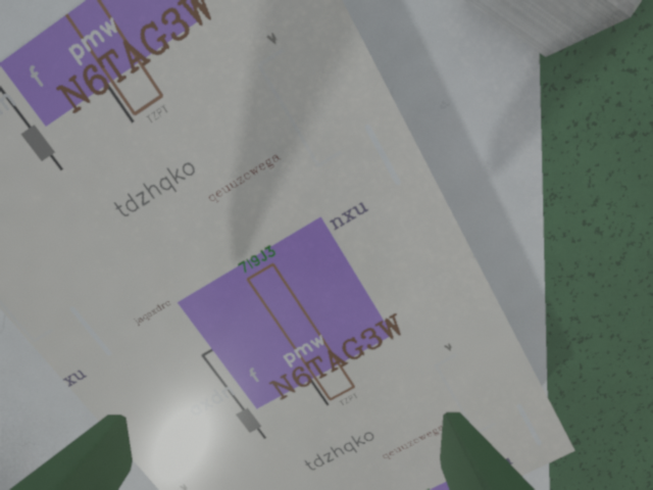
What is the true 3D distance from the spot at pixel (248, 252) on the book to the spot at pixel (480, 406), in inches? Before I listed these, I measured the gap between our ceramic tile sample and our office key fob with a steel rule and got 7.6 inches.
about 4 inches
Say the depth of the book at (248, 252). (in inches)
about 4.5 inches
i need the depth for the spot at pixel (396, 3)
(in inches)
about 4.9 inches
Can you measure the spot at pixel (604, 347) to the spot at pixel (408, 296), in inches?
about 4.1 inches
